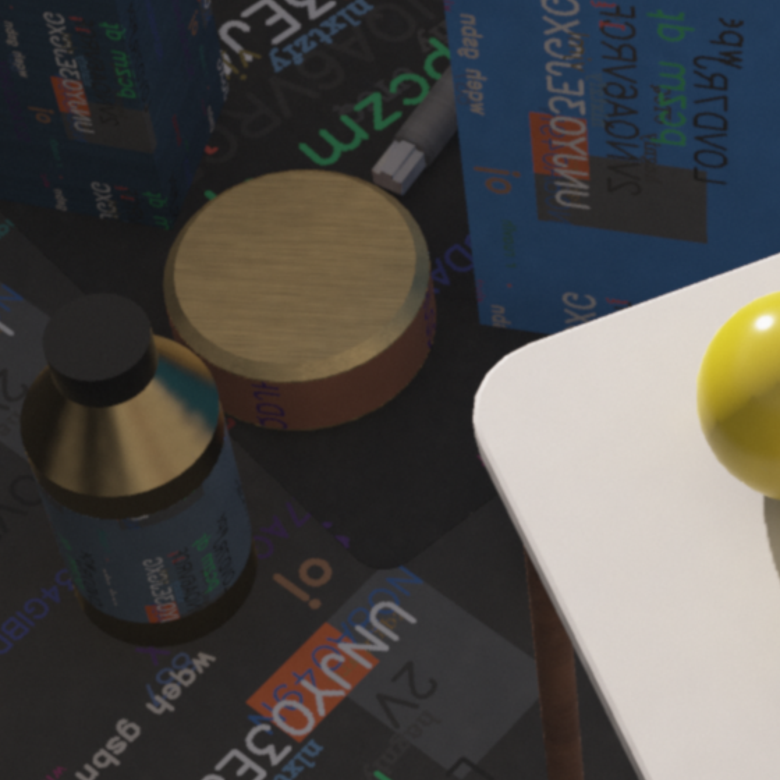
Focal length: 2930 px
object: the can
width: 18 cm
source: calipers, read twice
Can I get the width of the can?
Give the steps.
Physical size ≈ 18.0 cm (given)
Answer: 18.0 cm
